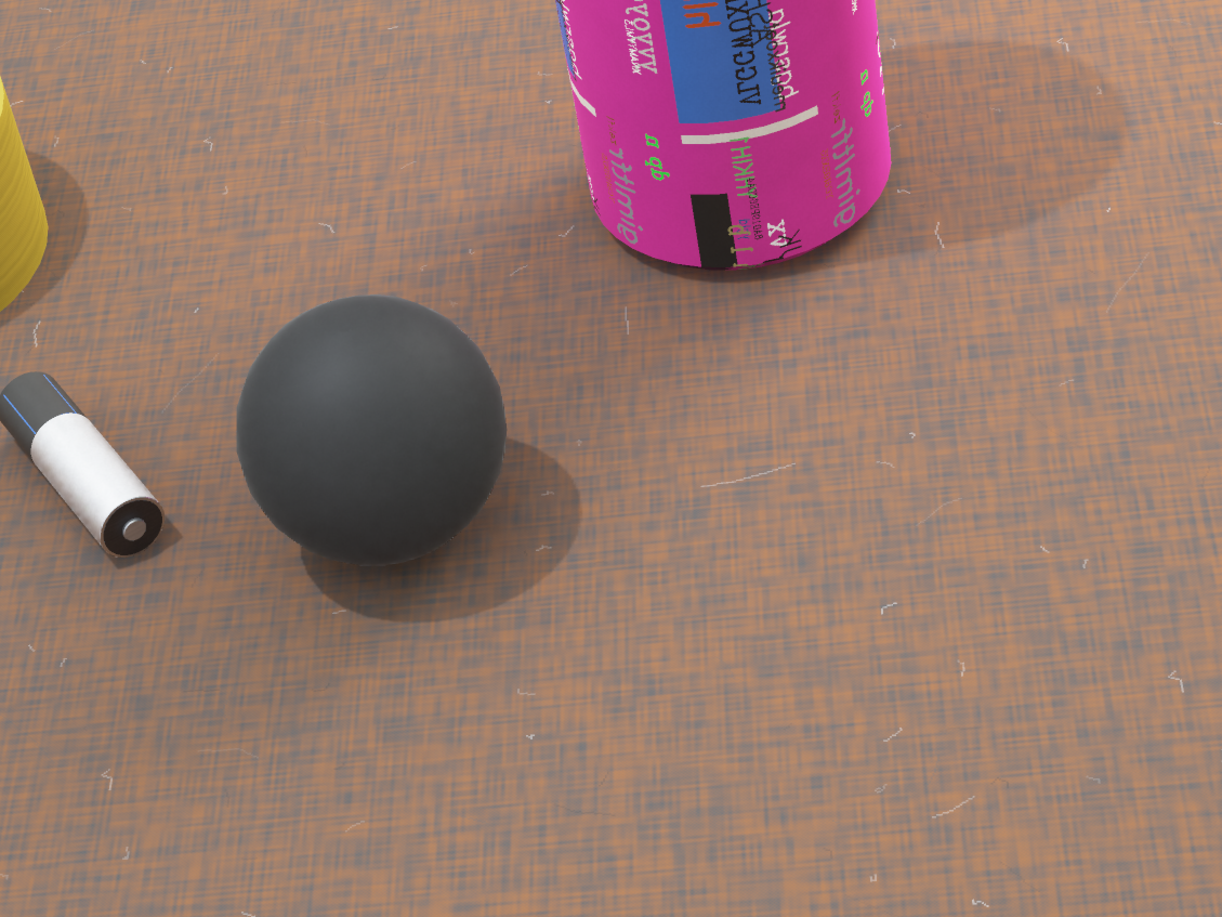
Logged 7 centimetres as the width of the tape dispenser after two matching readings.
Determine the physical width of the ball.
My estimate is 7 centimetres.
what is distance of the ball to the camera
Looks like 75 centimetres.
